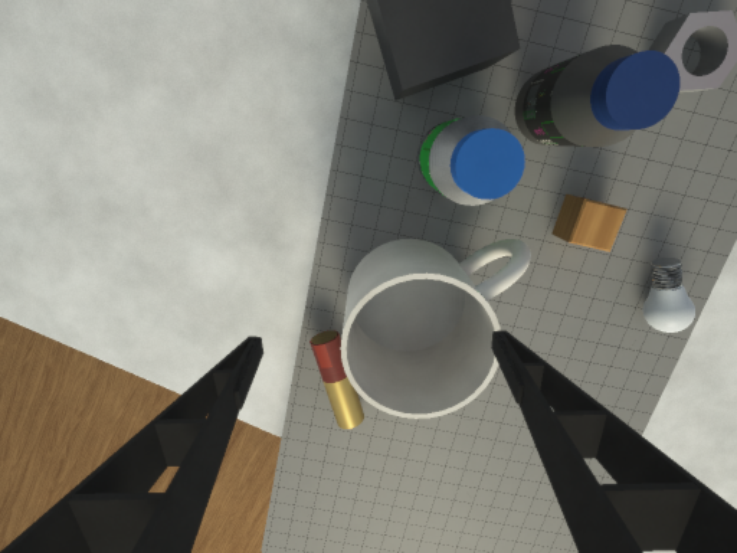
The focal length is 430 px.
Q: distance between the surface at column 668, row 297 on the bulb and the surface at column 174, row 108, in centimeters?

33.5 centimetres

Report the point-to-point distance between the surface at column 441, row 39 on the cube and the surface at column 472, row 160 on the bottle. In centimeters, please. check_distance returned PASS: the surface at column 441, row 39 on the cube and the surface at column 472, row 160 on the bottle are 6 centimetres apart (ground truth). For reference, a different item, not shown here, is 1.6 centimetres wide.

6 centimetres

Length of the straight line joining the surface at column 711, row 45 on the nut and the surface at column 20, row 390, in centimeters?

138.2 centimetres

